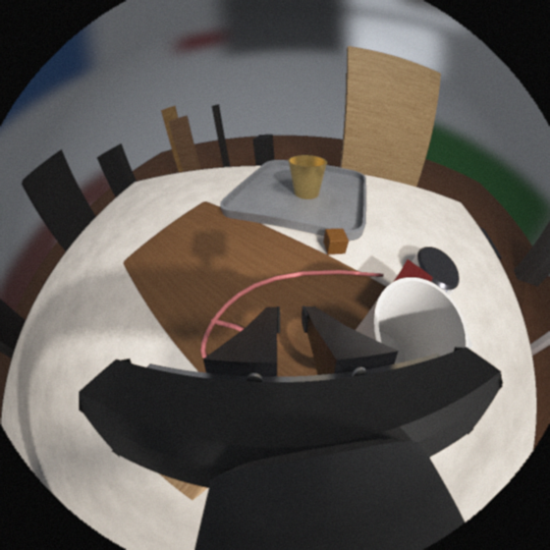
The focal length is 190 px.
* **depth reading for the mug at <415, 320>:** 15 centimetres
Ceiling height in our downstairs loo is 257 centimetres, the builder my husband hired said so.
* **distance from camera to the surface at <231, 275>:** 27 centimetres
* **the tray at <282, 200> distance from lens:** 38 centimetres
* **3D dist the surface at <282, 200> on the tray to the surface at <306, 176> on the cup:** 7 centimetres
